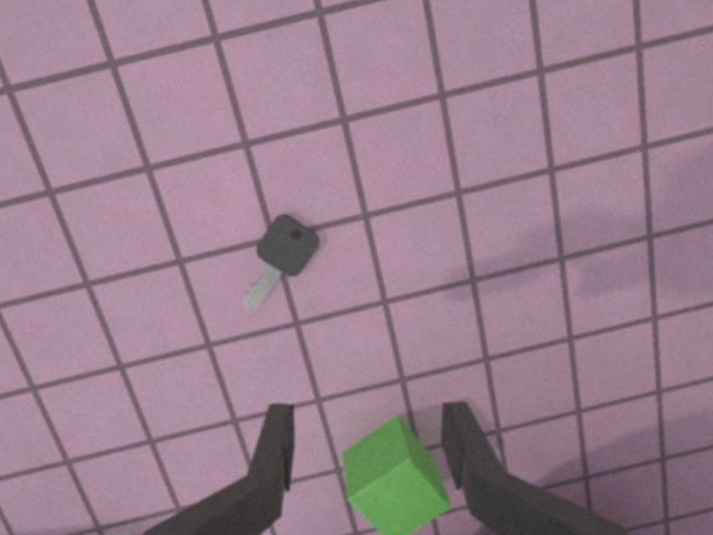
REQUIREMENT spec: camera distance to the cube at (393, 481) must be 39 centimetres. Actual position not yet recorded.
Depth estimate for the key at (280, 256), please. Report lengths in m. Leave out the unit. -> 0.202
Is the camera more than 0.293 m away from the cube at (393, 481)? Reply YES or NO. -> NO.
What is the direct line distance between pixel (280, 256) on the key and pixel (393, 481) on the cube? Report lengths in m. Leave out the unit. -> 0.096
